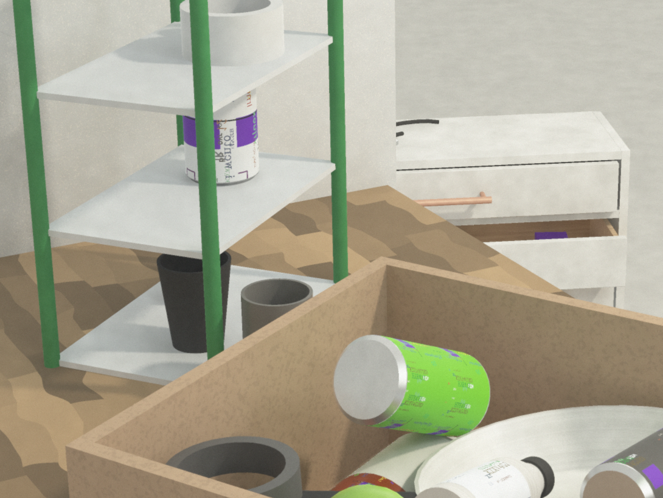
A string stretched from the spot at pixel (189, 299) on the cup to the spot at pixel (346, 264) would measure 24 centimetres.
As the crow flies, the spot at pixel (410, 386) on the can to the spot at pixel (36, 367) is 55 centimetres.
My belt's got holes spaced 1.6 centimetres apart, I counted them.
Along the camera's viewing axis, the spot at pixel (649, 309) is 350 centimetres out.
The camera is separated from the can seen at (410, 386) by 128 centimetres.
